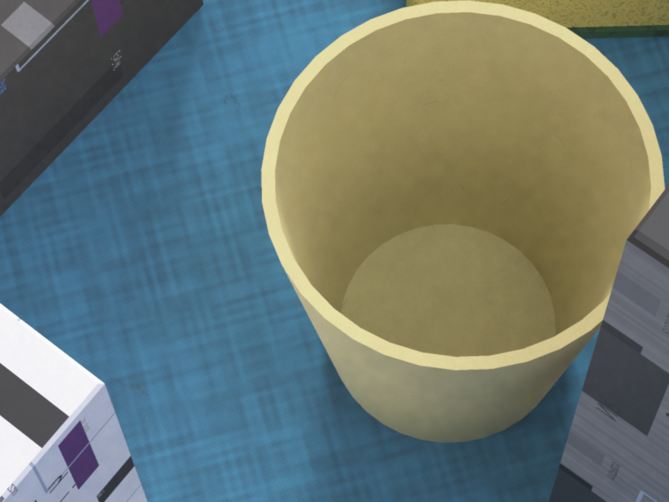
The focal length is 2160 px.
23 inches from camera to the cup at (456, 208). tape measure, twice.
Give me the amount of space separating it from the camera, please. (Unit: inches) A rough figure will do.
23 inches
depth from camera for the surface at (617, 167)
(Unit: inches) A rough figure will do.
About 20 inches
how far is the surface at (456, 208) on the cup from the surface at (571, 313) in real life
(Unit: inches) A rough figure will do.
About 2 inches
